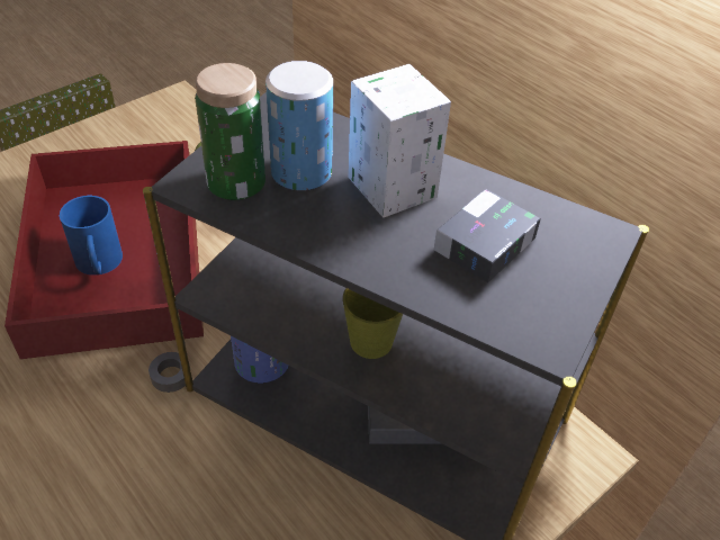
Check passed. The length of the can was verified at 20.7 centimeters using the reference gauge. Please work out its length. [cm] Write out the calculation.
Real size = 20.7 cm (from the question)
Answer: 20.7 cm
